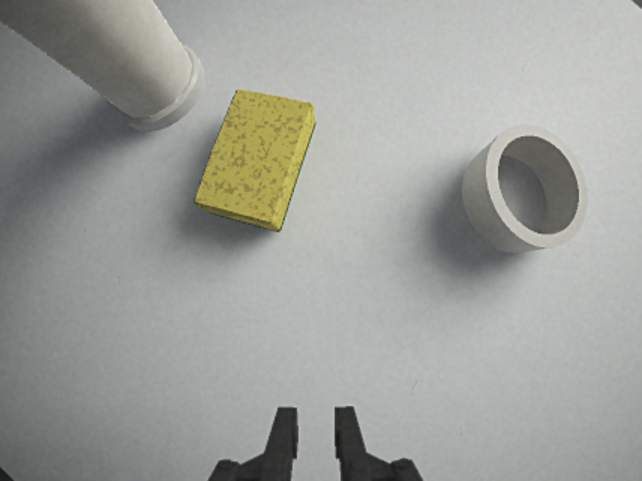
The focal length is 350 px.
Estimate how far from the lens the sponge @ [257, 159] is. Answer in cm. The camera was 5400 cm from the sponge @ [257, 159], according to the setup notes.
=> Roughly 23.7 cm. The 5400 cm figure must have the wrong number or unit.
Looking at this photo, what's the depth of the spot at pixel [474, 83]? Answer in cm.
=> Roughly 27.8 cm.
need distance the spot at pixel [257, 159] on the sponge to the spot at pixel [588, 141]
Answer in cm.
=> Roughly 31.9 cm.
